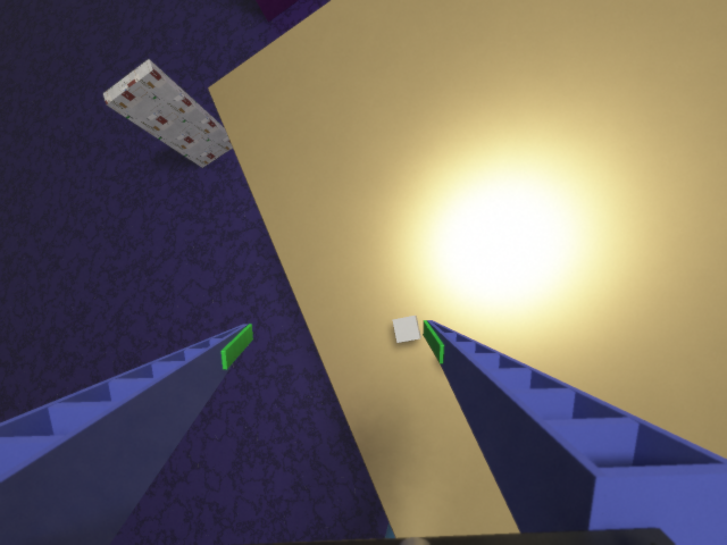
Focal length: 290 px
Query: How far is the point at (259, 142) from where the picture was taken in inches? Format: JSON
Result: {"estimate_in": 22.4}
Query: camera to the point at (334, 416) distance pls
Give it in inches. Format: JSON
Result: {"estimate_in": 48.4}
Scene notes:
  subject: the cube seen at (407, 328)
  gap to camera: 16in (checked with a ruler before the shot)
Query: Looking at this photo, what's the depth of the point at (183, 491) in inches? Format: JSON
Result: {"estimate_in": 52.4}
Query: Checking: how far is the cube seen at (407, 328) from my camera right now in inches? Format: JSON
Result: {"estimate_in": 16}
